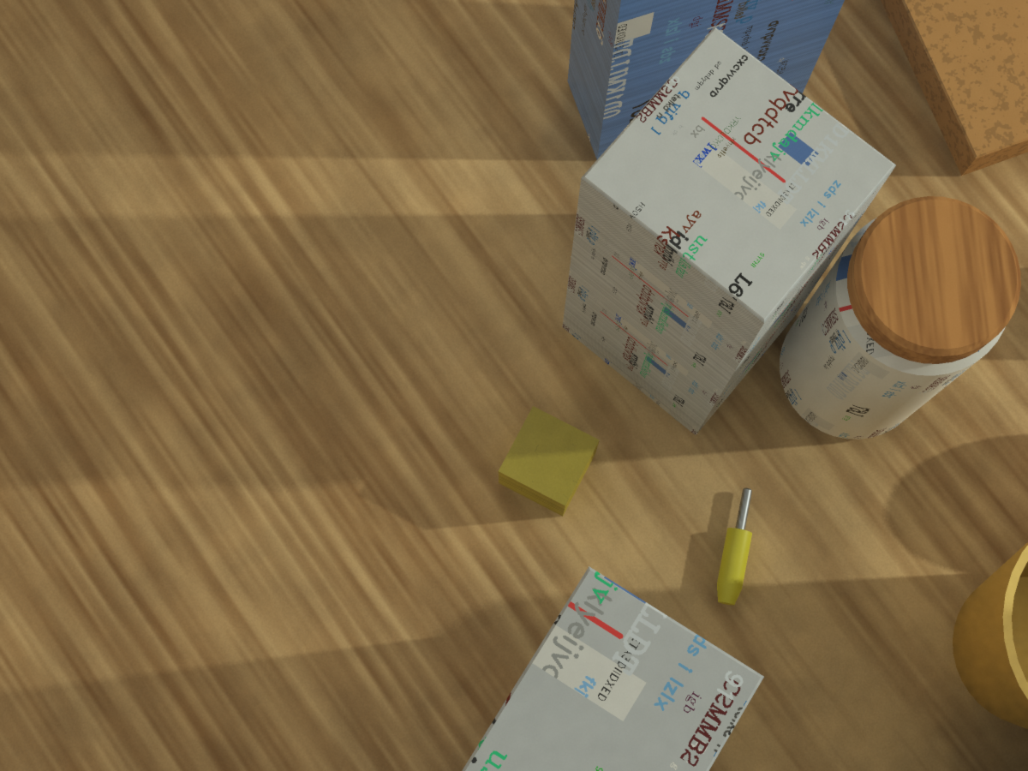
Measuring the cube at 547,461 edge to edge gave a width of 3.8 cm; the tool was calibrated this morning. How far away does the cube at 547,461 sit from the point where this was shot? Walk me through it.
Physical size ≈ 3.8 cm (given)
Edges: (513, 443), (582, 478)
Apparent size = √((582 − 513)² + (478 − 443)²) = 77 px
Focal length ≈ 1550 px
Depth = focal length × physical size ÷ apparent size = 1550 × 3.8 ÷ 77 = 76.5 cm
